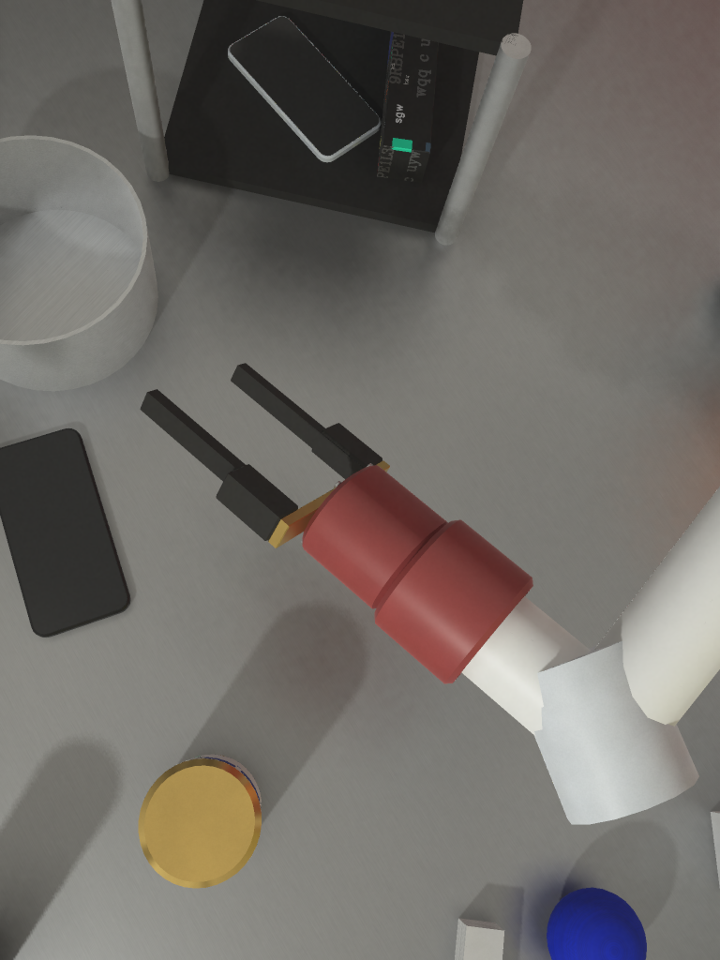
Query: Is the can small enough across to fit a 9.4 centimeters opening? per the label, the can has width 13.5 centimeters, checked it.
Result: Nope
